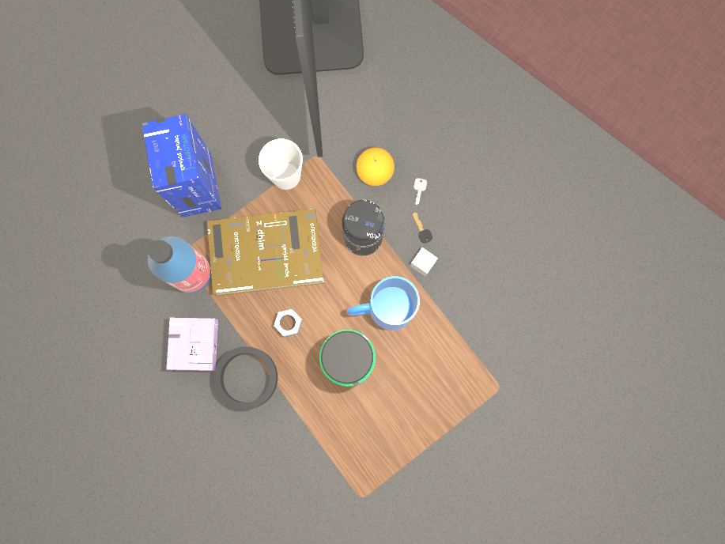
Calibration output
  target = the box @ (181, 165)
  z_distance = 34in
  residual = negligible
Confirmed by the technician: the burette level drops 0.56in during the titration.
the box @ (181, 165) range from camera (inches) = 34
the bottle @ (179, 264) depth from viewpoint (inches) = 33.9
